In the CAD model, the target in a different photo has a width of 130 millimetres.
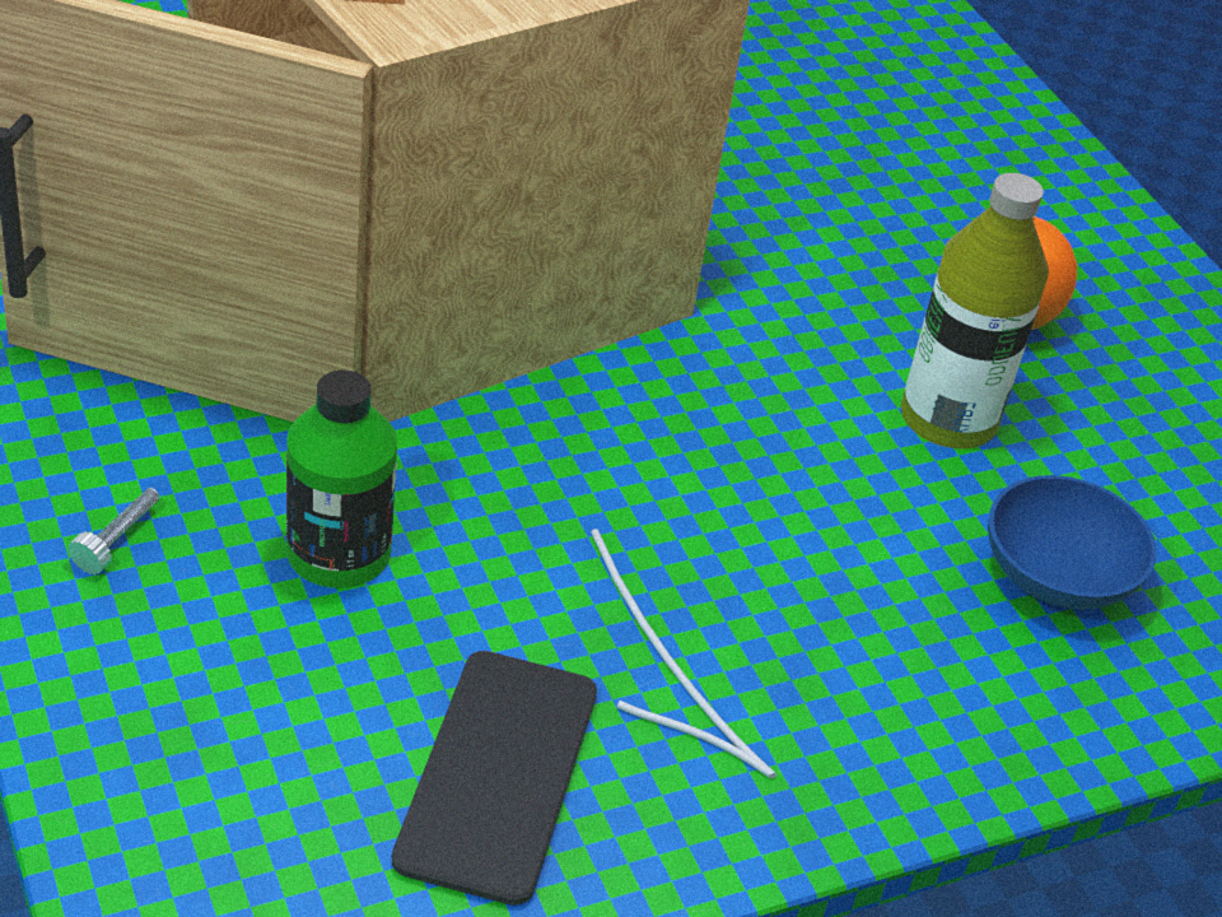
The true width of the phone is 76 millimetres.
